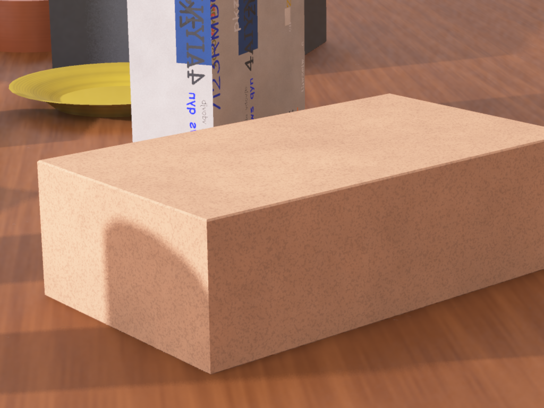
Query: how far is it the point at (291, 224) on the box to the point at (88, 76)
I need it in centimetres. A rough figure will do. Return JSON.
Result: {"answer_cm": 61}
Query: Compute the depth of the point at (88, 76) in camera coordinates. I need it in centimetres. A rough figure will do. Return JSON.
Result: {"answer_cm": 122}
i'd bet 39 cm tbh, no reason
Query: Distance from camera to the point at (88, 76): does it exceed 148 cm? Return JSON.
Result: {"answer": false}
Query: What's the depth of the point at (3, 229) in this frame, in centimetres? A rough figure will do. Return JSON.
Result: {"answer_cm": 84}
